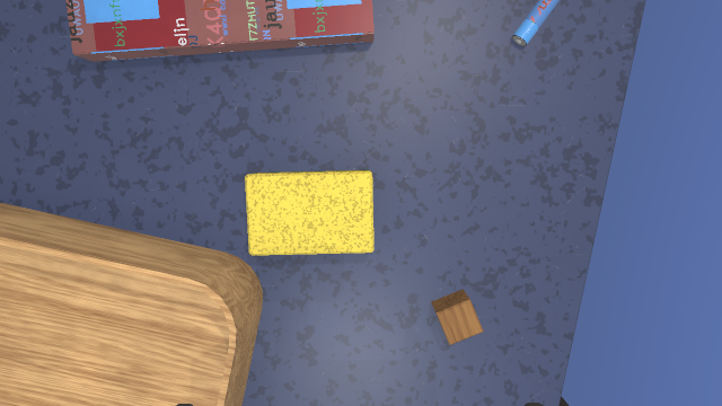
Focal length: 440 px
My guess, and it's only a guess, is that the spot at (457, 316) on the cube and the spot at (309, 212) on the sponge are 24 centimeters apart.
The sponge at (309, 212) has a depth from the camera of 36.6 centimeters.
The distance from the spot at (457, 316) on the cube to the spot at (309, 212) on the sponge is 15.4 centimeters.
